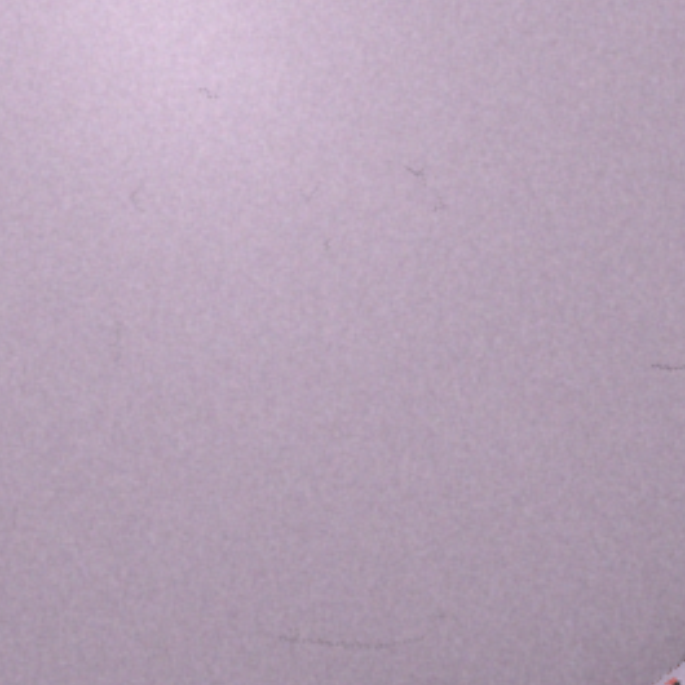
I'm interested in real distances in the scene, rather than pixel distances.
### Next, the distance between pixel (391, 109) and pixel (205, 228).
Around 4.4 centimetres

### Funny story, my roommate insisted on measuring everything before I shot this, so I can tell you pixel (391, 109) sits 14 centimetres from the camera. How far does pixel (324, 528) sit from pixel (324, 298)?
Around 4.2 centimetres

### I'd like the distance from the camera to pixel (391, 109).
14 centimetres

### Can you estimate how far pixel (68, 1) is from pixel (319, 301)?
Around 8.2 centimetres

